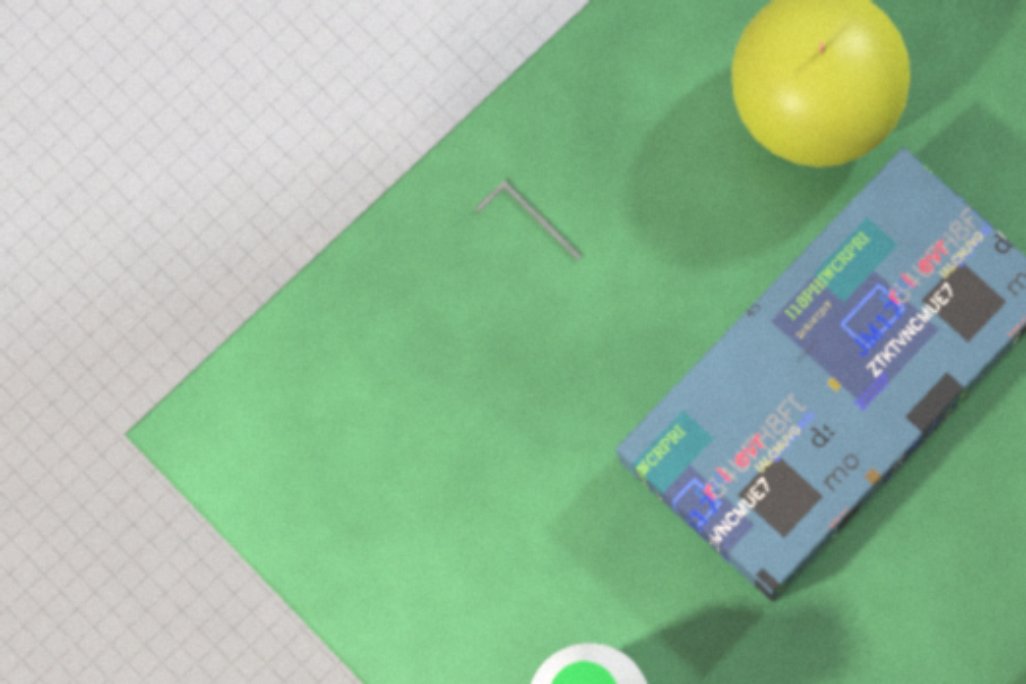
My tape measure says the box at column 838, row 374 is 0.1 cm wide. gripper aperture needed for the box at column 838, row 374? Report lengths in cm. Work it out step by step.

0.1 cm can't be right, so I'll go by the picture.
Distance ≈ 137.6 cm
Endpoints: (759, 298), (918, 447)
Size in the image = √((918 − 759)² + (447 − 298)²) = 218 px
Focal length ≈ 3040 px
Real size = distance × size in the image / focal length = 137.6 × 218 / 3040 = 9.9 cm
